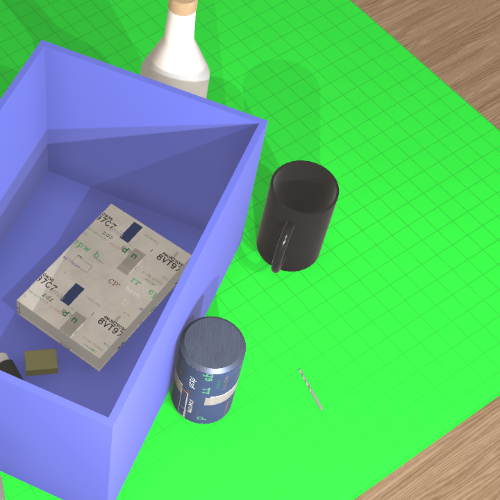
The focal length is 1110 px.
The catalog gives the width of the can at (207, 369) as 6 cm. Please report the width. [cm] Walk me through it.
Real span ≈ 6.0 cm (from the question)
So the width is 6.0 cm.
